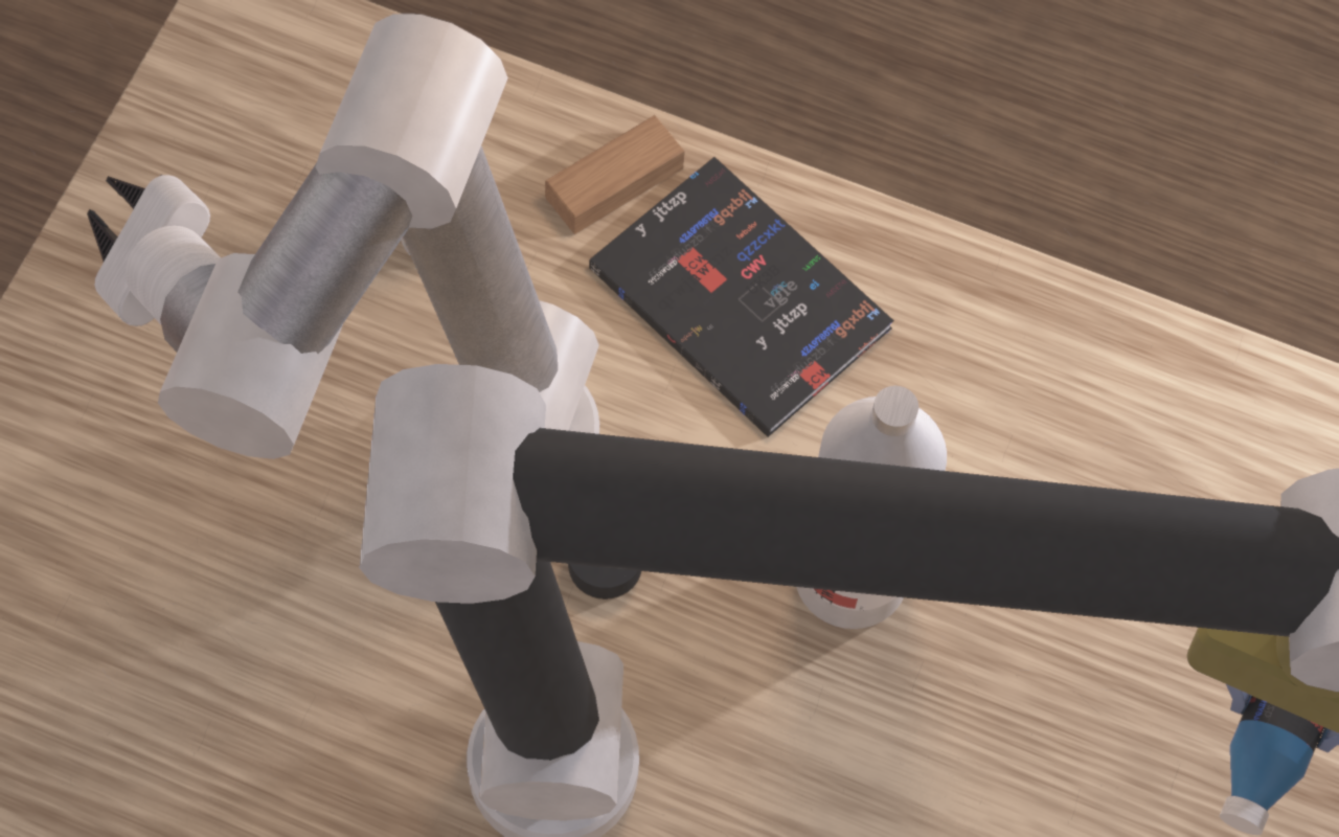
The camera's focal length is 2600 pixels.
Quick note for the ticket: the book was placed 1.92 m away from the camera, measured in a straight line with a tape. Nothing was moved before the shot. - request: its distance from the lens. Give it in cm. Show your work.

Distance from the camera ≈ 192.0 cm (as stated)
No estimate is needed, so the answer is 192.0 cm.
